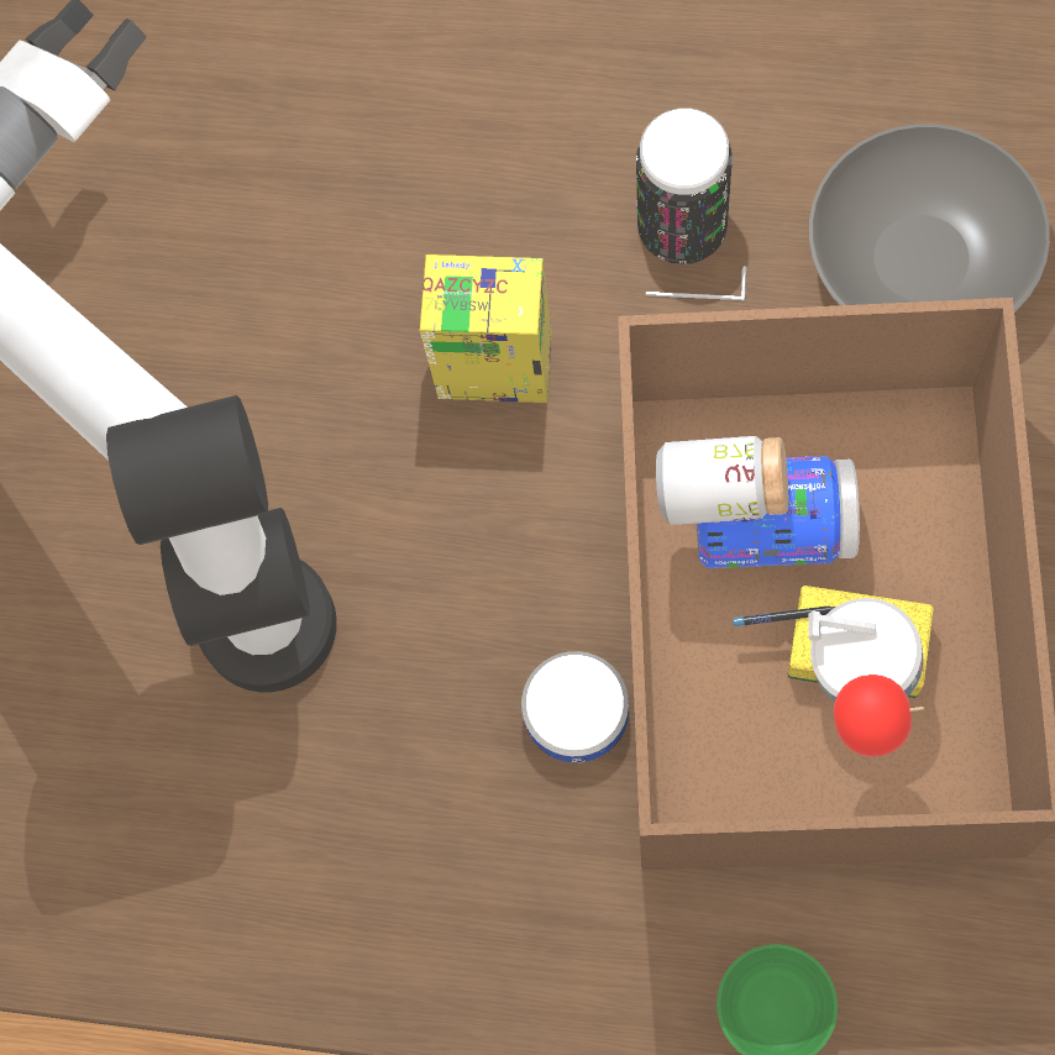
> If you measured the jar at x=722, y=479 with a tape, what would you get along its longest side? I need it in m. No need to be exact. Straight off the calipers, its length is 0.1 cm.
About 0.1 meters, going by the photo. Is 0.1 cm a typo?
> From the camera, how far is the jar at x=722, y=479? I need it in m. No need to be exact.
about 1.6 meters
